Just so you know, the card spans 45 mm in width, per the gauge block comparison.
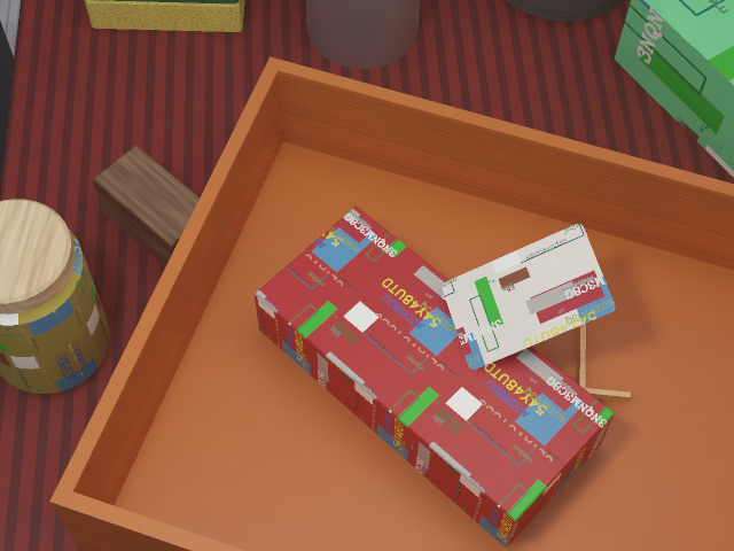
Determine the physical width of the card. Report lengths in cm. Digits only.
4.5

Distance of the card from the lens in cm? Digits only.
55.4

